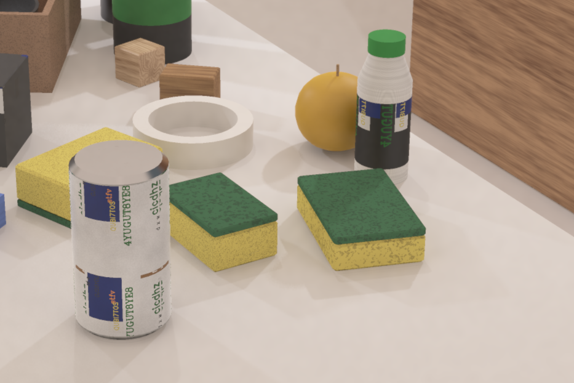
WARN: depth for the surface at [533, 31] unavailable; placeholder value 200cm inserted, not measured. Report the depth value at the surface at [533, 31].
Roughly 269cm

